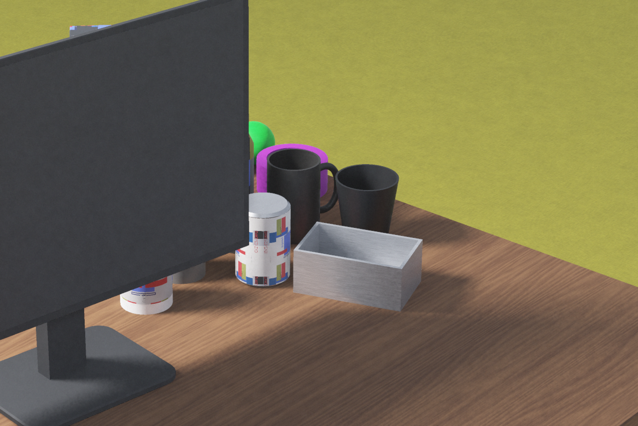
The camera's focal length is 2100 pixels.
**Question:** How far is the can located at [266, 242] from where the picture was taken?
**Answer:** Estimated at 9.1 feet.

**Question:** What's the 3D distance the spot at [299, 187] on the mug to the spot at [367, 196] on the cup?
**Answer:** About 0.3 feet.

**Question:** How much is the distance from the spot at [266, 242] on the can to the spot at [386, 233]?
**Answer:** Somewhere around 0.5 feet.

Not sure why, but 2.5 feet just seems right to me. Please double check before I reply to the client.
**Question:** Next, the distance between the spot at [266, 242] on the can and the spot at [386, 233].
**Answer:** About 0.5 feet, straight-line.

